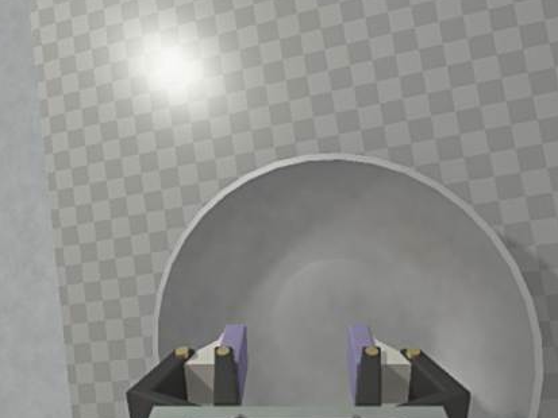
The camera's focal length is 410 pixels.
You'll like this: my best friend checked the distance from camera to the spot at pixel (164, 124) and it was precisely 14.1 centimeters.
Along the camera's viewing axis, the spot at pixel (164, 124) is 14.1 centimeters out.
